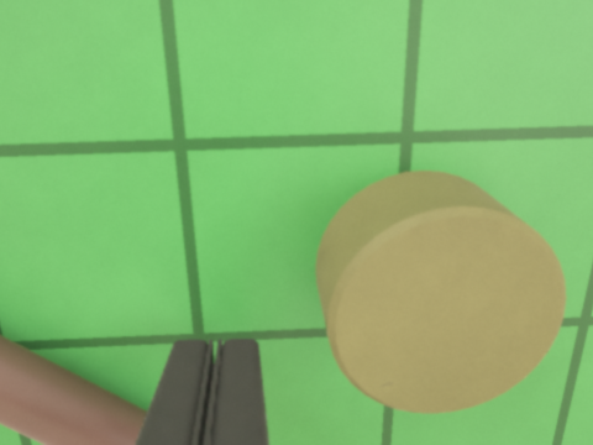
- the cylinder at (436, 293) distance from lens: 8.8 centimeters.
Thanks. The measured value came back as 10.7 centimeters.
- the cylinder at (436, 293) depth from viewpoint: 10.7 centimeters.
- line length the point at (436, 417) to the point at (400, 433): 1.2 centimeters.
